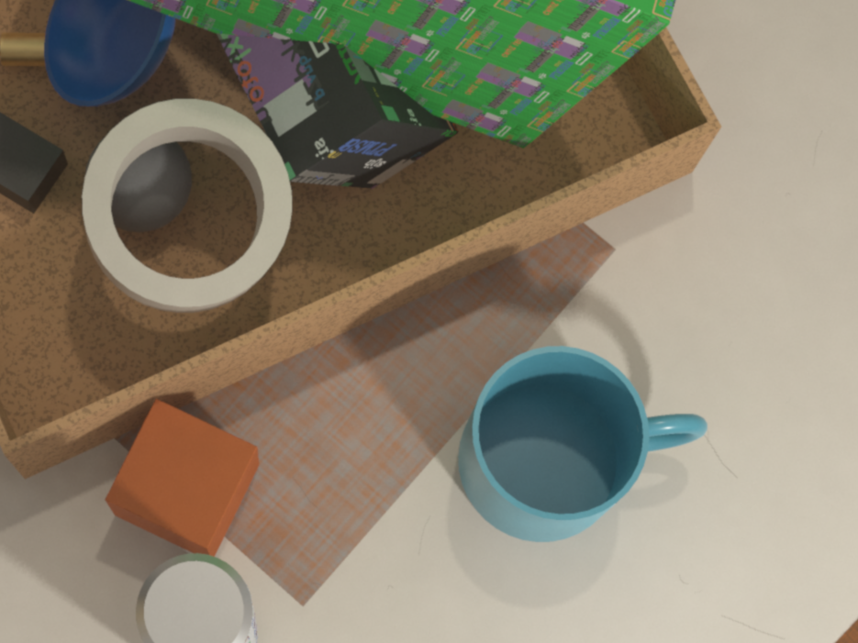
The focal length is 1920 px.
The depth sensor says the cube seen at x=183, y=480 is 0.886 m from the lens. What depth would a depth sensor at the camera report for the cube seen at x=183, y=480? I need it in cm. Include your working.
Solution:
Distance: about 88.6 cm (your figure)
Answer: 88.6 cm
